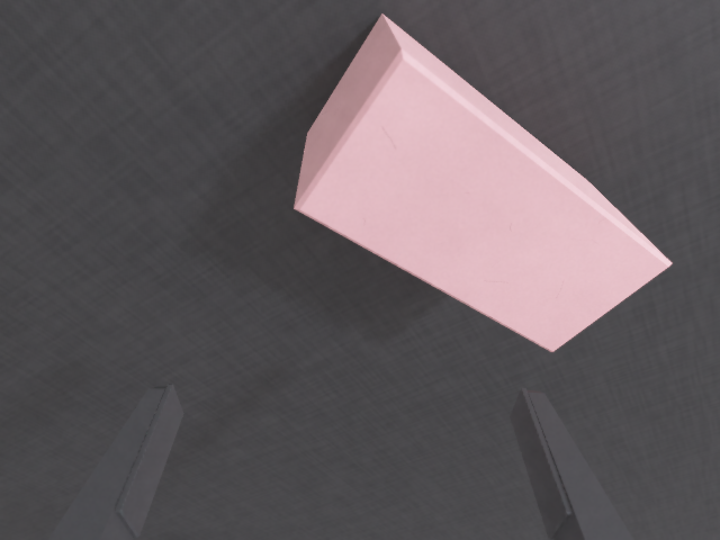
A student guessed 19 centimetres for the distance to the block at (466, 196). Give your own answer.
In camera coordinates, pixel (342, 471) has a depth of 30.4 centimetres.
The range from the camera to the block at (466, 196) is 11.1 centimetres.
